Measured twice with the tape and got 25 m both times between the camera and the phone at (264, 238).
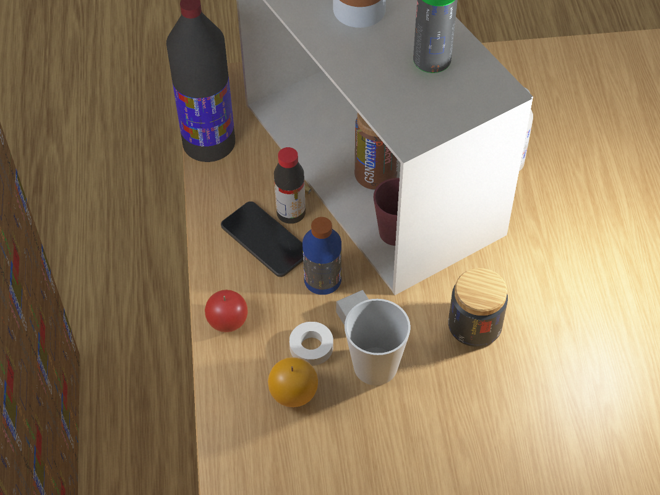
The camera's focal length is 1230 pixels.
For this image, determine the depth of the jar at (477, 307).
It's about 1.74 m away.
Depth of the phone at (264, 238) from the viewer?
About 1.92 m, going by the photo. Is 25 m a typo?
